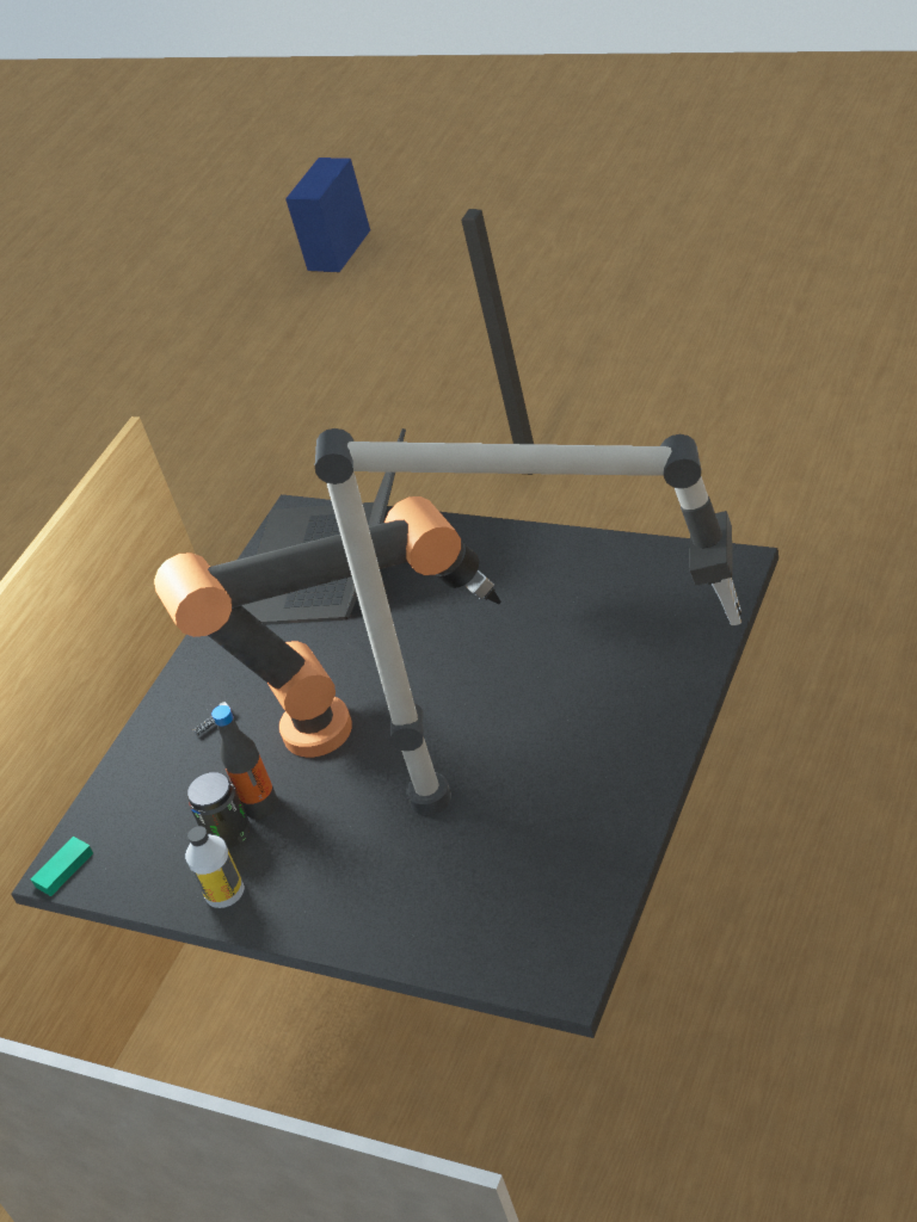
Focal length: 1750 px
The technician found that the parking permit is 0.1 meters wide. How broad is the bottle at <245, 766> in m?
0.06
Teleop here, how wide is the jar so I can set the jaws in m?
0.07
